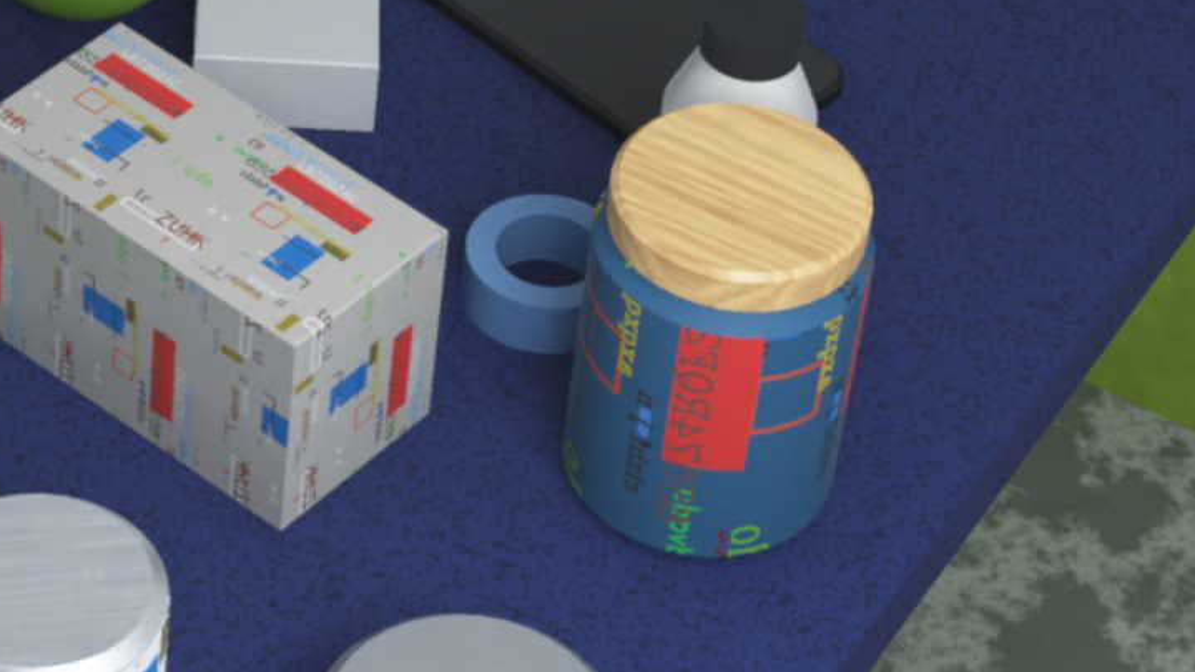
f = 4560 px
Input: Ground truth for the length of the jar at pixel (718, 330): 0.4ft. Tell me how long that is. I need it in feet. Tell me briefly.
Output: The longest visible dimension of the jar at pixel (718, 330) is 0.4ft.
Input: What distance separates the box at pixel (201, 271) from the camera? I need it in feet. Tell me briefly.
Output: The distance between the lens and the box at pixel (201, 271) is 3.9ft.
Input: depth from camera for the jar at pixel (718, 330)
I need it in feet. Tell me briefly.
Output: Along the camera's viewing axis, the jar at pixel (718, 330) is 3.8ft out.
